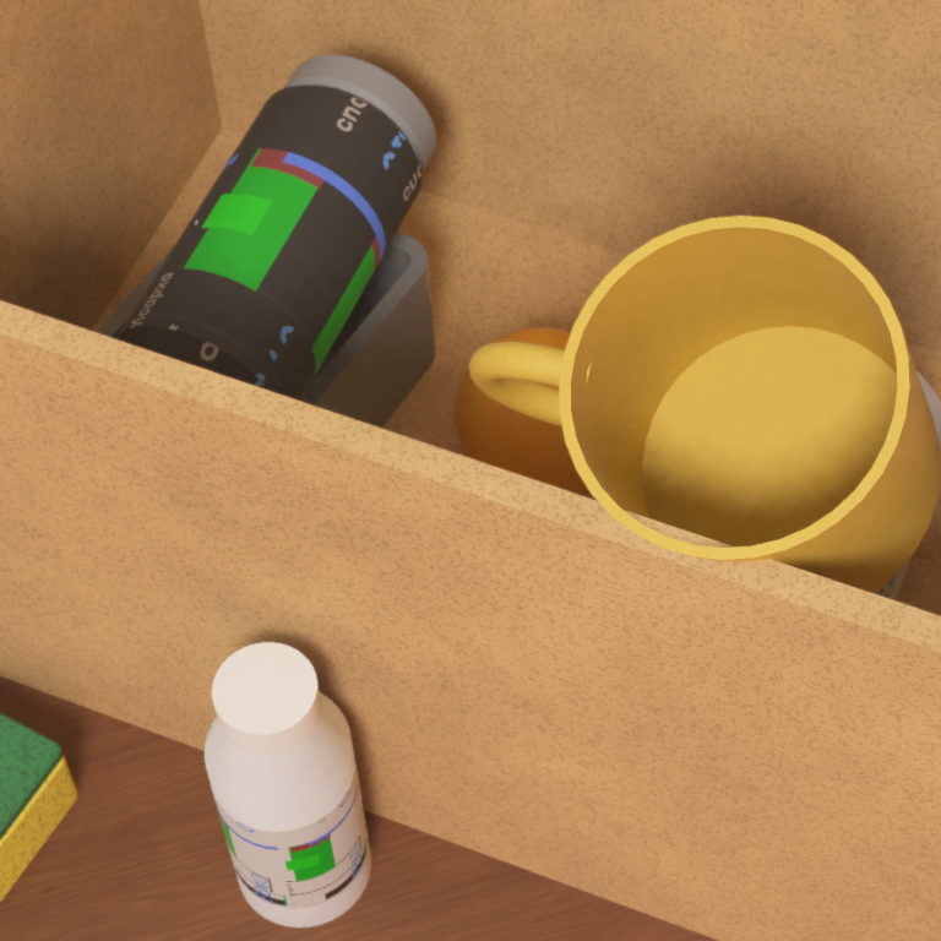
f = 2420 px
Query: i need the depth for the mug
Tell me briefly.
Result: Maybe 27.8 inches.
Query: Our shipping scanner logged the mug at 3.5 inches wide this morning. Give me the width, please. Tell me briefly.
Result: 3.5 inches wide.
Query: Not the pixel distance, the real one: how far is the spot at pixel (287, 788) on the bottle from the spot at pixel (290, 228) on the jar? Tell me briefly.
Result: Straight line: 7.6 inches.
